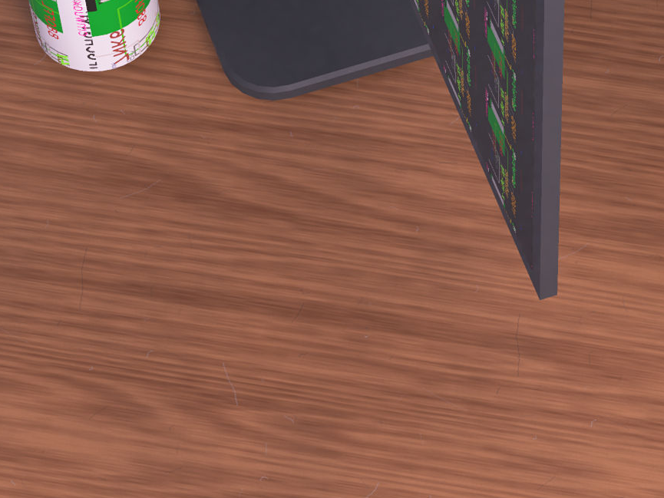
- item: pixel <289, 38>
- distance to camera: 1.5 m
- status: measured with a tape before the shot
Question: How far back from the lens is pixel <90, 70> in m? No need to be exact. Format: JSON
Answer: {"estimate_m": 1.5}

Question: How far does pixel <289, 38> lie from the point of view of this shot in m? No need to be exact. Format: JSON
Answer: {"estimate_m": 1.5}

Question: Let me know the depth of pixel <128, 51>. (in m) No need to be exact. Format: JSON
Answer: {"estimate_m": 1.5}

